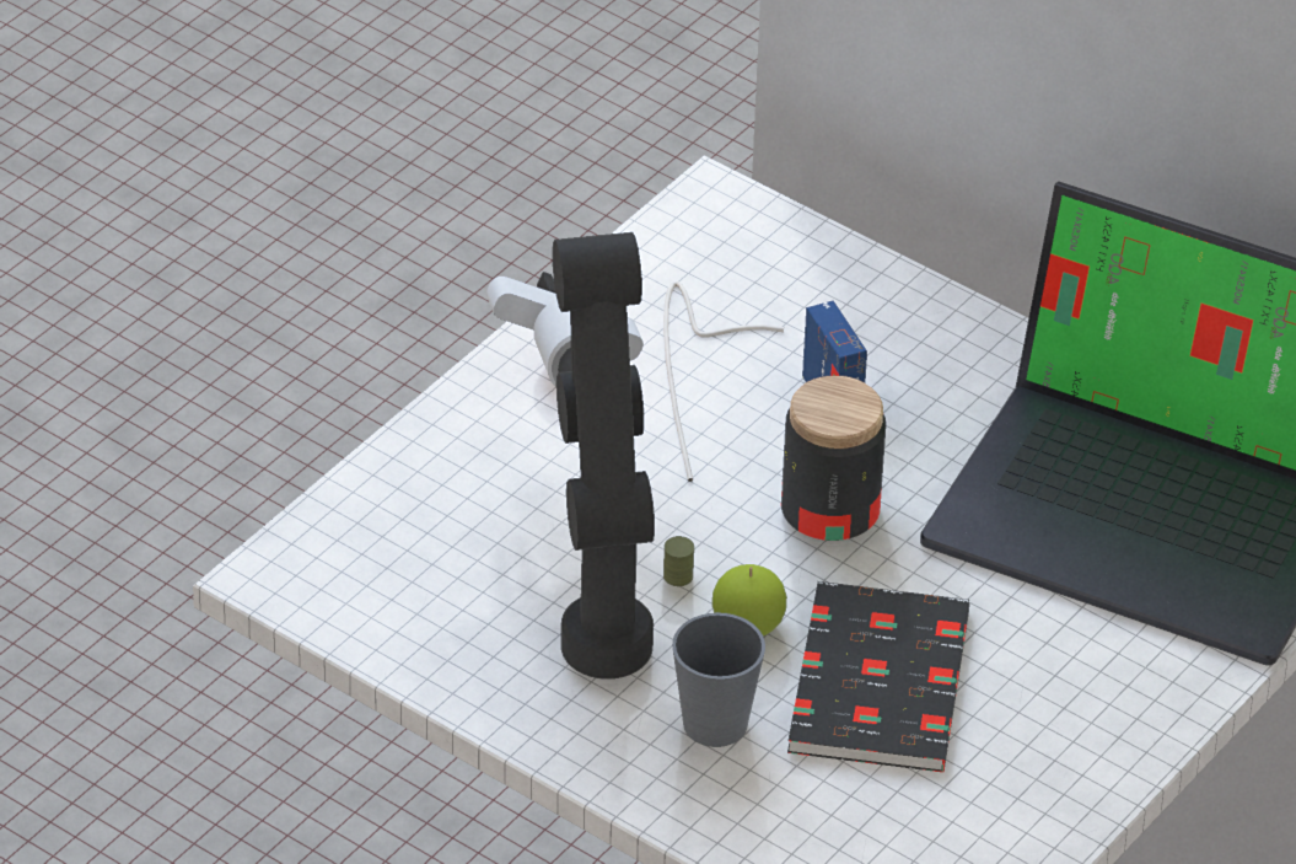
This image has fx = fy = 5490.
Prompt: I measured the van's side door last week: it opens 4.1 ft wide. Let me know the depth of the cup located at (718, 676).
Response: Estimated at 15 ft.

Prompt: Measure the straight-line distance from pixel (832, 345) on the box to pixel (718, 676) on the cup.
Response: Somewhere around 1.4 ft.

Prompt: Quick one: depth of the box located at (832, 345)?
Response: That's 16.1 ft.

